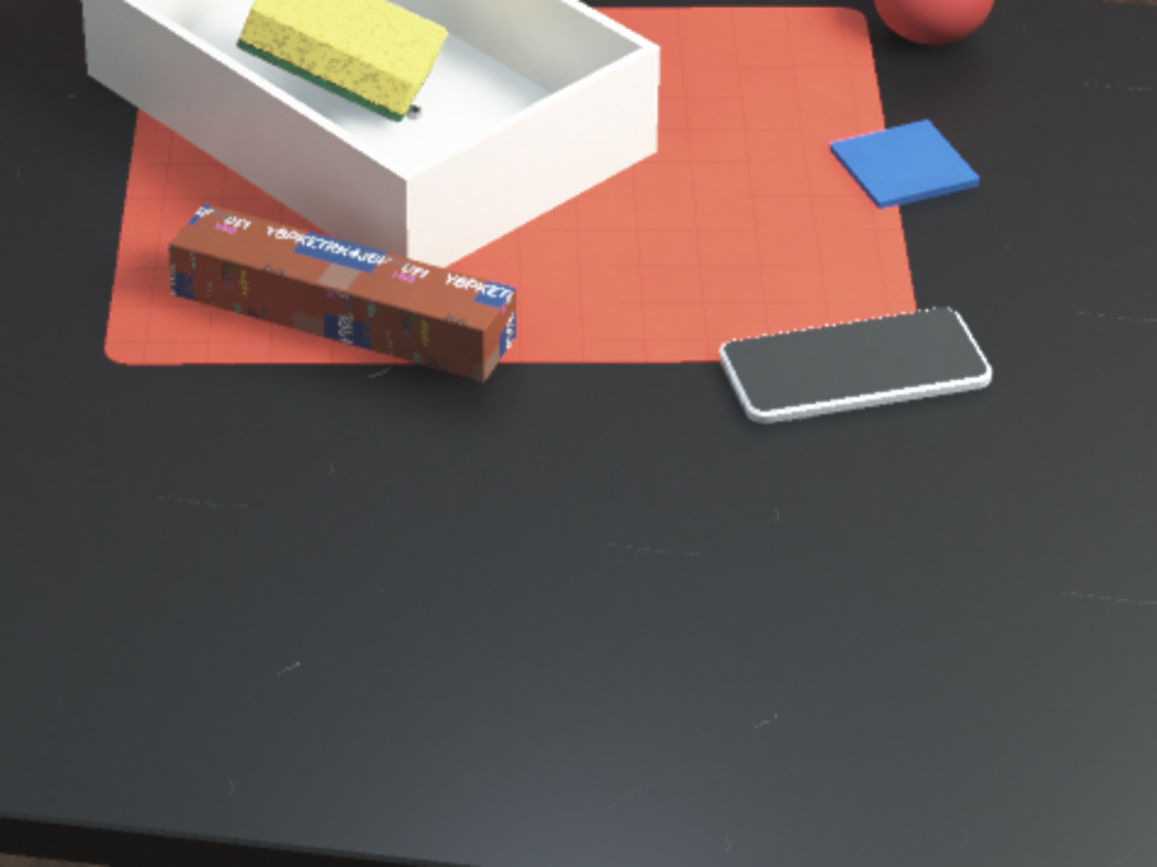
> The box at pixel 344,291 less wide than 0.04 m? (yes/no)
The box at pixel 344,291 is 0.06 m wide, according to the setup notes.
No.
